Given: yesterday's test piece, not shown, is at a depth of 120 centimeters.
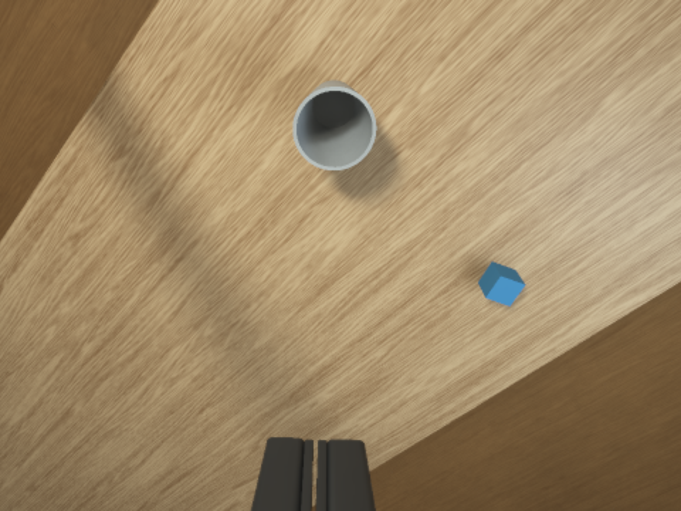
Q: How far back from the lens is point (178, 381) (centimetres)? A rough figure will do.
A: 62 centimeters.
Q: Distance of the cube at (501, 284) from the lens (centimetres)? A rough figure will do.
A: 51 centimeters.
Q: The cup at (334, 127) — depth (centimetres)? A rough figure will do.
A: 45 centimeters.
